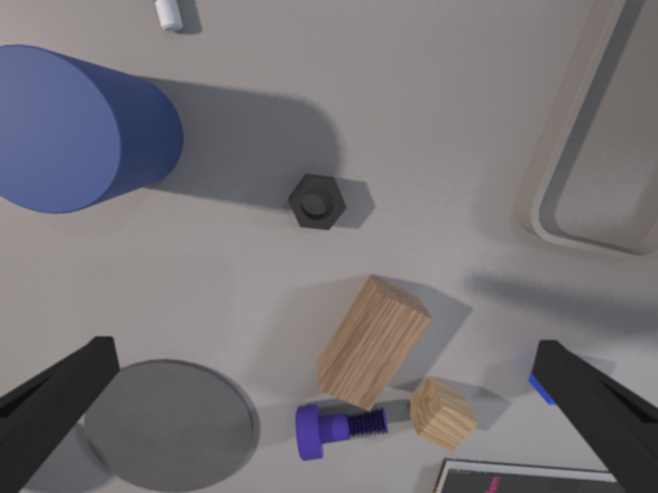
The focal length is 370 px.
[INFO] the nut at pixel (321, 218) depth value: 18.9 cm
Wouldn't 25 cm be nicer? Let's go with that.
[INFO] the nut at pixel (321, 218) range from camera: 18.9 cm
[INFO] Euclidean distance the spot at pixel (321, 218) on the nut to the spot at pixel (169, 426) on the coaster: 16.6 cm
